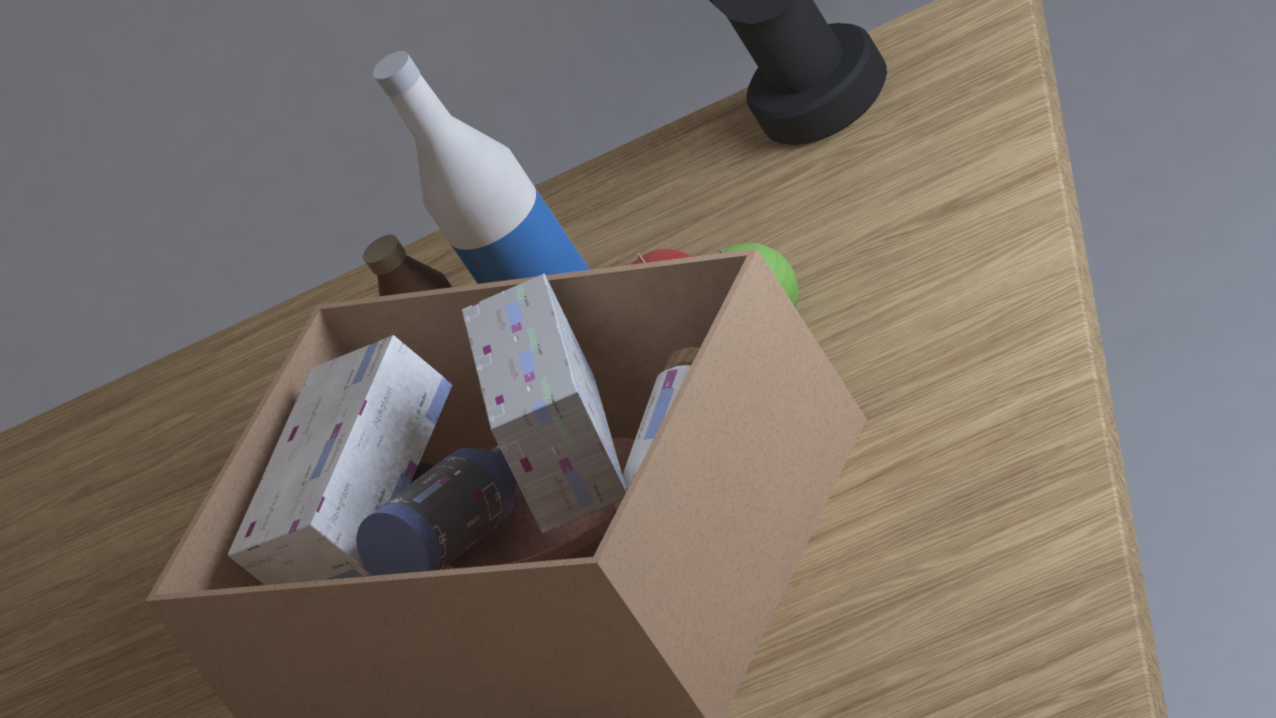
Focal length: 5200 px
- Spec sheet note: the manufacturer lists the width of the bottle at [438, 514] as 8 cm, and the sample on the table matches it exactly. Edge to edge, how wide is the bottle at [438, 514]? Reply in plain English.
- The width of the bottle at [438, 514] is 8 cm.
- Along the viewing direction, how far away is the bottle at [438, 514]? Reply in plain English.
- Measured from the camera, the bottle at [438, 514] is 483 cm away.
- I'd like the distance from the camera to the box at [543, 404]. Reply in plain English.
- The depth of the box at [543, 404] is 470 cm.
